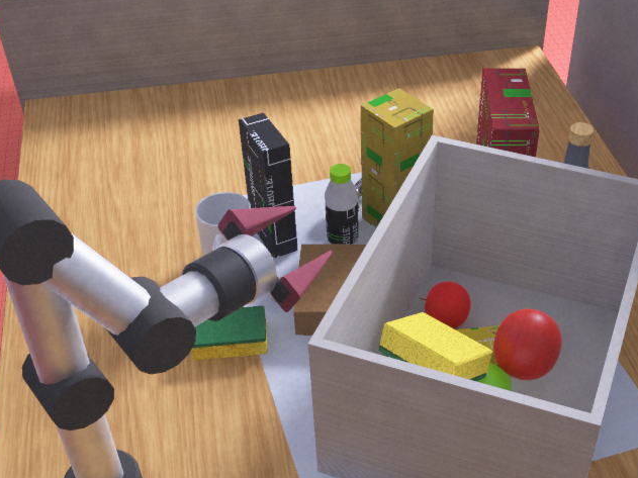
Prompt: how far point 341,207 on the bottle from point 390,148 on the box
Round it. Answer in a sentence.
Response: The straight-line distance between point 341,207 on the bottle and point 390,148 on the box is 0.11 metres.

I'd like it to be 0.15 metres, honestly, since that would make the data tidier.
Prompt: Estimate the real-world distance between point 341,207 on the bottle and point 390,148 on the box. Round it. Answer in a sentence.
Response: As the crow flies, point 341,207 on the bottle to point 390,148 on the box is 0.11 metres.

